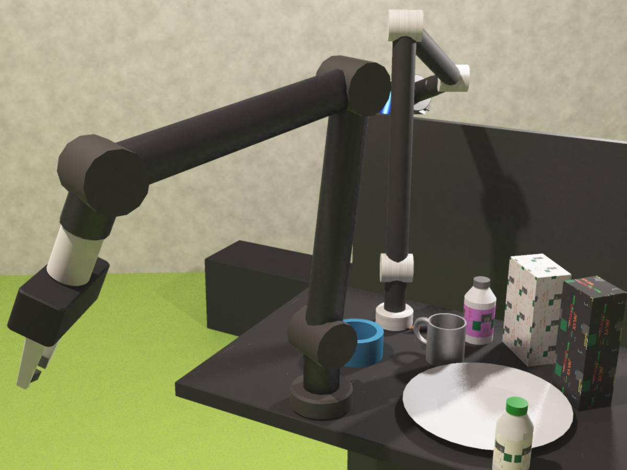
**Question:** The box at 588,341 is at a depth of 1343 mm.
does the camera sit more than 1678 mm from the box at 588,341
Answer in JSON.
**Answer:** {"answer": false}

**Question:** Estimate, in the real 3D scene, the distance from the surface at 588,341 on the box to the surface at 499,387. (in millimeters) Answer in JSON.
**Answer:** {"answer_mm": 181}

